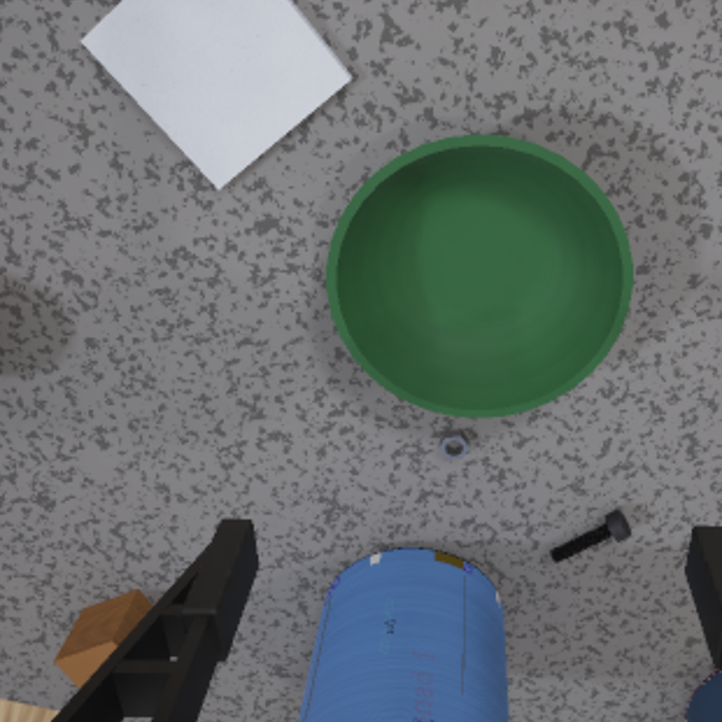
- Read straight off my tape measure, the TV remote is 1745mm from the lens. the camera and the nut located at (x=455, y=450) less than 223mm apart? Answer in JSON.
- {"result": false}
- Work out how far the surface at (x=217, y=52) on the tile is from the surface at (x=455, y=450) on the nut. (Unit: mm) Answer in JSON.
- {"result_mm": 153}
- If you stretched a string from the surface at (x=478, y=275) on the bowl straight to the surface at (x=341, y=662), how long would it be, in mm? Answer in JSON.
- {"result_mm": 138}
